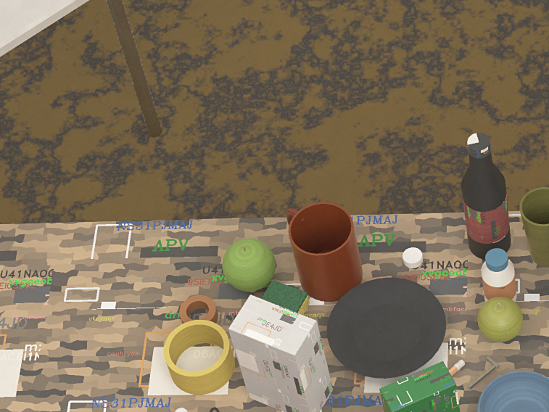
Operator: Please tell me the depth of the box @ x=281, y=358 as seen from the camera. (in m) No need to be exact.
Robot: 2.6 m
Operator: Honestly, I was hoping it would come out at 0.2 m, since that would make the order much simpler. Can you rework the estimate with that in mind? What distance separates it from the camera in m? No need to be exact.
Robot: 2.6 m
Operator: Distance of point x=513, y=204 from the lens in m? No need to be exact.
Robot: 3.7 m
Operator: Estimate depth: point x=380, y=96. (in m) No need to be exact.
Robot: 3.9 m
